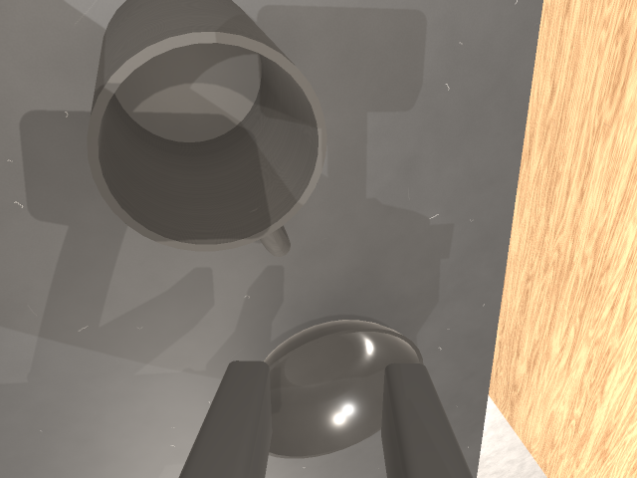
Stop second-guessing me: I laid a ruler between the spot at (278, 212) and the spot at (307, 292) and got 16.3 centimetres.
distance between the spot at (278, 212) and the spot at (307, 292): 16.3 centimetres
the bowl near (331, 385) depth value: 40 centimetres
